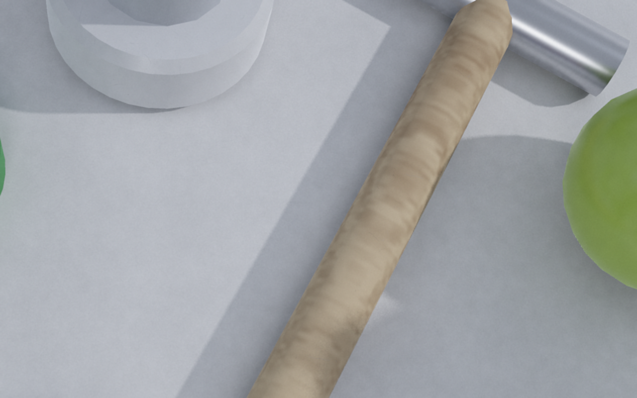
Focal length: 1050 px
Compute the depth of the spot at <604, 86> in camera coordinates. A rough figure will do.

0.43 m.

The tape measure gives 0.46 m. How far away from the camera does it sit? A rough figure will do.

0.46 m.

